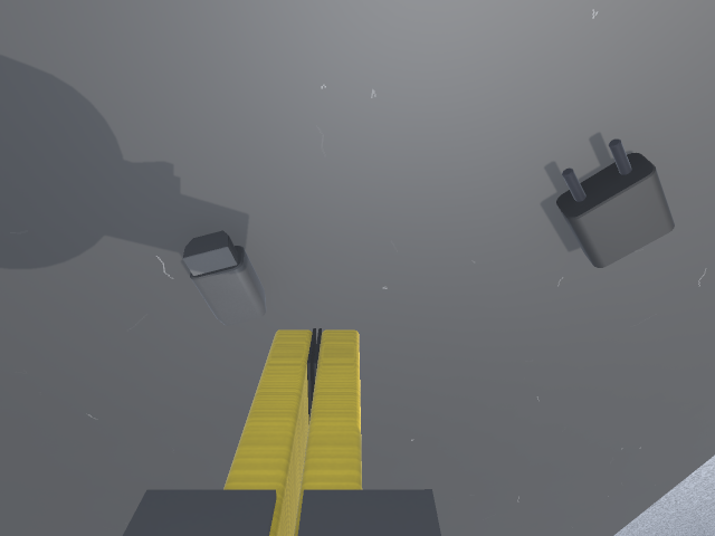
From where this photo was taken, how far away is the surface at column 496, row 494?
The z-distance from the camera to the surface at column 496, row 494 is 0.418 m.
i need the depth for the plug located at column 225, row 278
The plug located at column 225, row 278 sits 0.193 m from the camera.
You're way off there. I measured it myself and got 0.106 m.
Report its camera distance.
The depth of the plug located at column 225, row 278 is 0.106 m.
